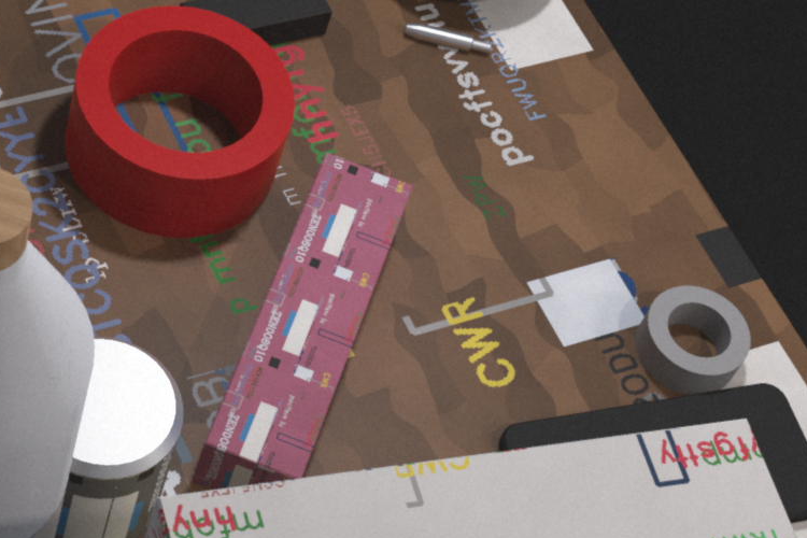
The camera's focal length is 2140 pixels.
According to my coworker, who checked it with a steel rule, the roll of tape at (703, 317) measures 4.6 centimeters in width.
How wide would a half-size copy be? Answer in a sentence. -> It works out to 2.3 centimeters.
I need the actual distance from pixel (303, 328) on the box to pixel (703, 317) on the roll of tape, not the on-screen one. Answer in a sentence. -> As the crow flies, pixel (303, 328) on the box to pixel (703, 317) on the roll of tape is 19.7 centimeters.
